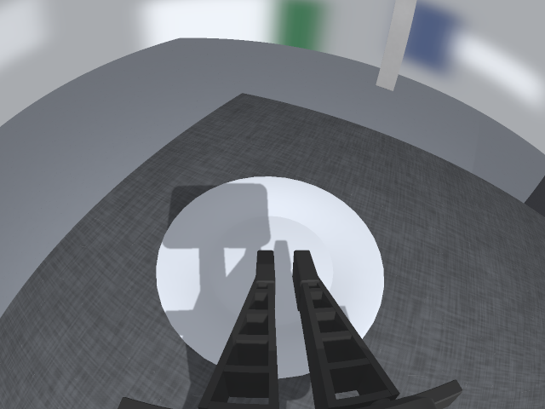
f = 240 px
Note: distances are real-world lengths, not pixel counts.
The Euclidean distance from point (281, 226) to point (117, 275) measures 5.7 inches.
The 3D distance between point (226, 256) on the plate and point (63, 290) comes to 5.9 inches.
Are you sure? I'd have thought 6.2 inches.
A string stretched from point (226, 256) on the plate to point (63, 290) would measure 5.9 inches.
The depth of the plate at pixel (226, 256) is 7.2 inches.
